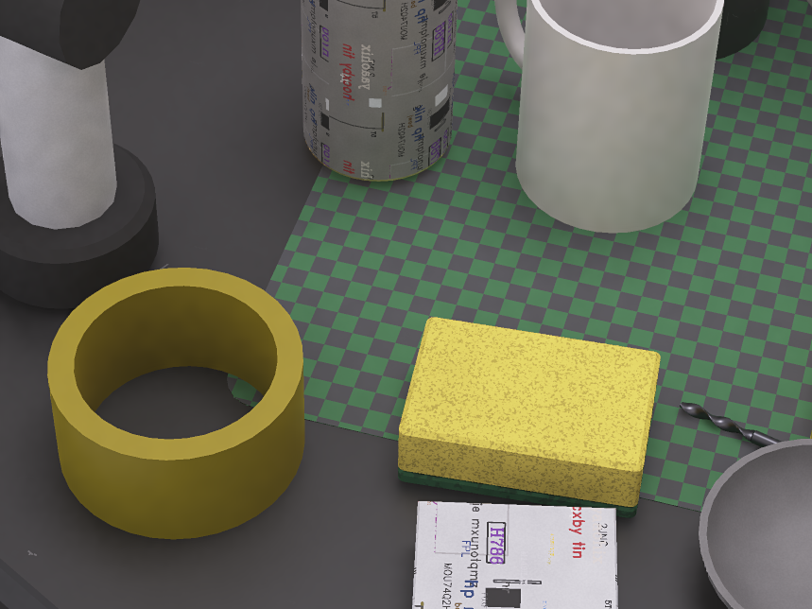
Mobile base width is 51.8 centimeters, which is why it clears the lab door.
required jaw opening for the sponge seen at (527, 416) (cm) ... 6.6
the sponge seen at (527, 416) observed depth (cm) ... 89.1
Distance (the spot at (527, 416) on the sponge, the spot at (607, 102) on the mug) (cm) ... 14.1
